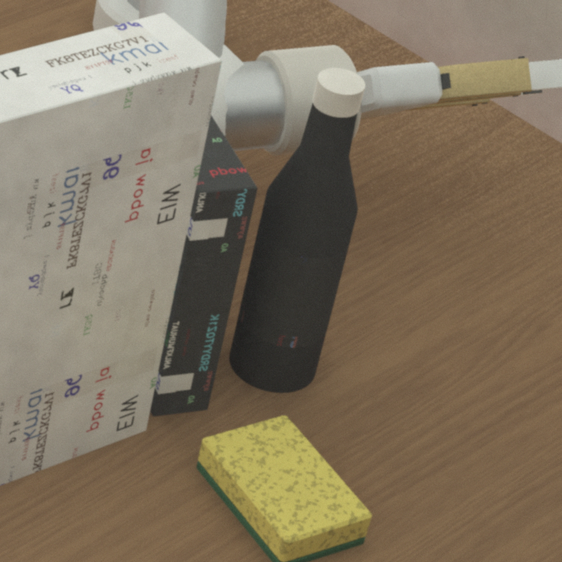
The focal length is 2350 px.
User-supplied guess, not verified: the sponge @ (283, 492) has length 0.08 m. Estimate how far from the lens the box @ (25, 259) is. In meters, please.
~1.35 m

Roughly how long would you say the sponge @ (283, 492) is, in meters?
~0.1 m

